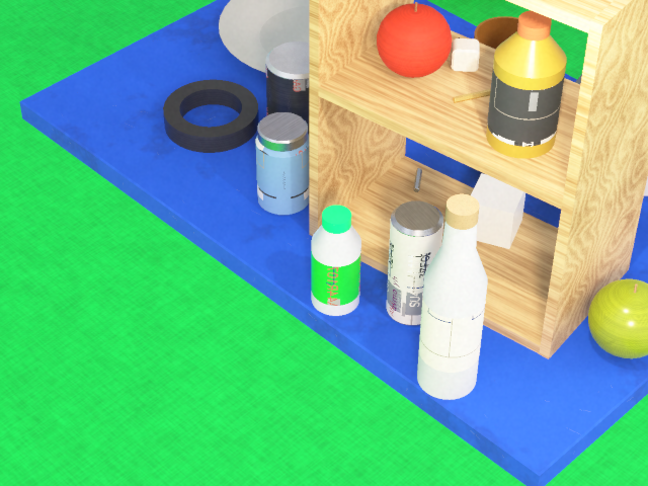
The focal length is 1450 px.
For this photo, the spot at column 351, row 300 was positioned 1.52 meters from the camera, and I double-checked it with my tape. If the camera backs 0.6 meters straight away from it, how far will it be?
2.12 meters
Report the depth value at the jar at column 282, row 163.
1.59 meters
